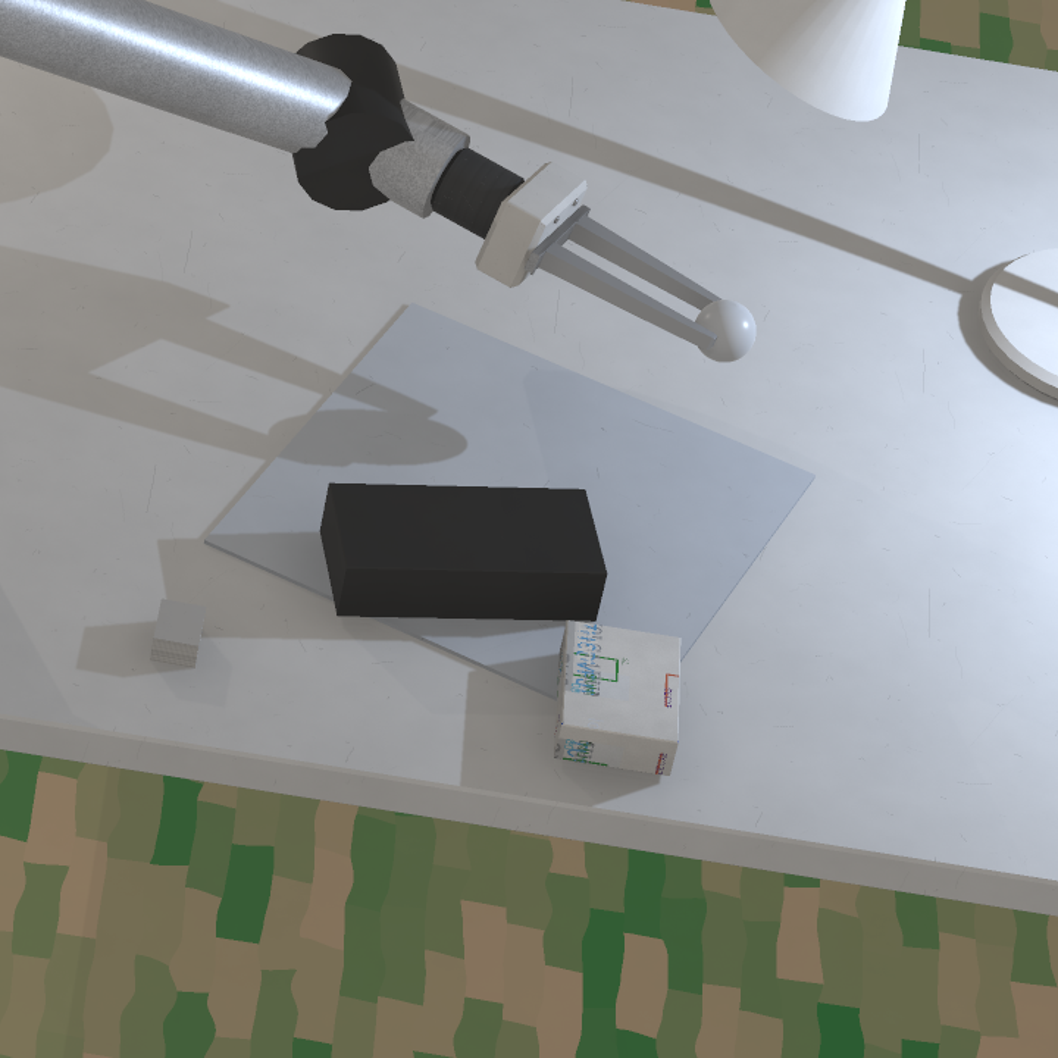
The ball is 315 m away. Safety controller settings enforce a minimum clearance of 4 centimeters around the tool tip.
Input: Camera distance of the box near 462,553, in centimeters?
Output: roughly 307 centimeters
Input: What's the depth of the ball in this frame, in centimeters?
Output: I think there's been a mix-up: it looks like 315 centimeters, not 315 m.
